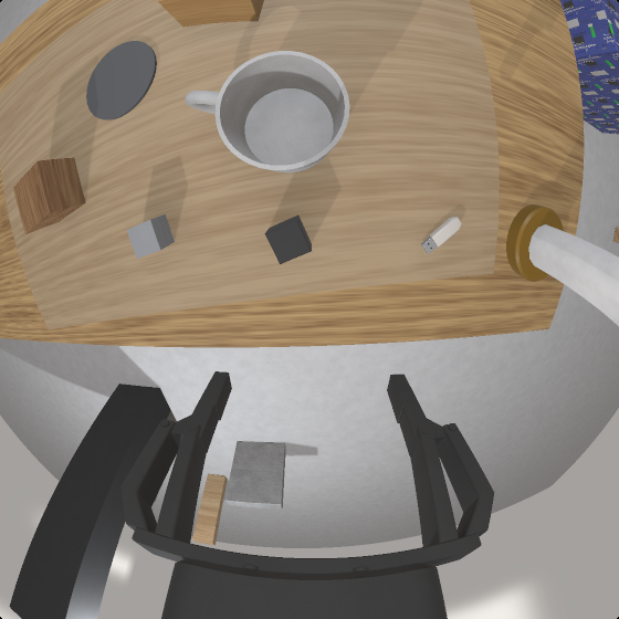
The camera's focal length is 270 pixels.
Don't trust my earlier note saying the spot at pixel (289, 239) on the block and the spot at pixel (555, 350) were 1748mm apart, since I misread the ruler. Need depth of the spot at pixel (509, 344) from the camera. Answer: Around 1175mm.
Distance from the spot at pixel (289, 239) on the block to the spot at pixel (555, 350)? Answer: That's roughly 1917mm.
